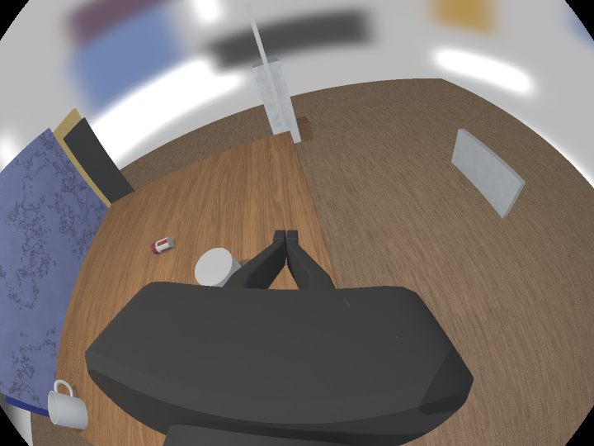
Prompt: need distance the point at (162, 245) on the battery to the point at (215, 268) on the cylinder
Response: 22.1 centimeters

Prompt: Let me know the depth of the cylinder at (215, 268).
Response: 27.1 centimeters

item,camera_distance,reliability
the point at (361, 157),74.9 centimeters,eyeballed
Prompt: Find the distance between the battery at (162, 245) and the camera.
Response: 40 centimeters

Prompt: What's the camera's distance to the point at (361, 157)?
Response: 202.7 centimeters

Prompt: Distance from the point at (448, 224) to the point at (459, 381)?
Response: 167.6 centimeters

